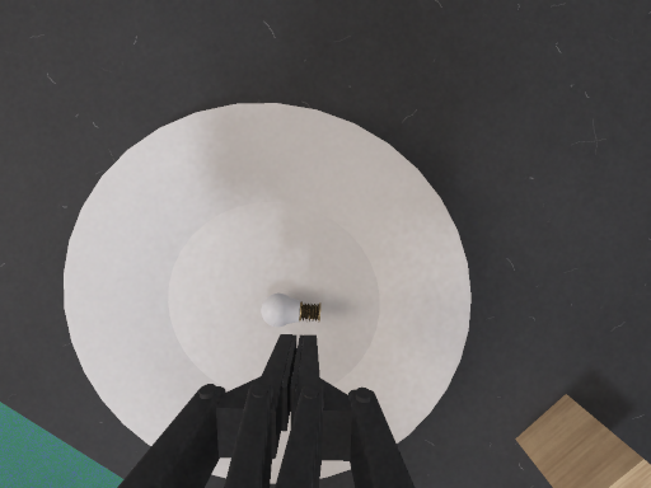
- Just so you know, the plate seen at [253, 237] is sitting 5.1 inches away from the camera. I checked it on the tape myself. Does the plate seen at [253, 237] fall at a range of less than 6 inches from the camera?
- yes
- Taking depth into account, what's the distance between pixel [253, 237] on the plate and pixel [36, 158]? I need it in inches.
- around 4 inches
